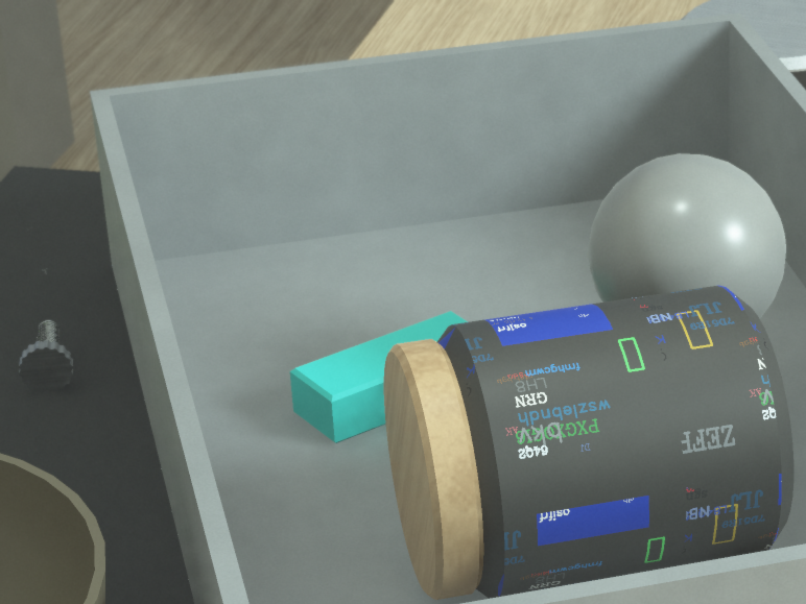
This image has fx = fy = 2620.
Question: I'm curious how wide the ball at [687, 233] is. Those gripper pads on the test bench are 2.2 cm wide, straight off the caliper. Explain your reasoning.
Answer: Depth: about 87.3 cm
Endpoints: (593, 222), (784, 241)
Size in pixels = sqrt((784 - 593)^2 + (241 - 222)^2) = 192 px
True size = depth * size in pixels / focal length = 87.3 * 192 / 2620 = 6.4 cm
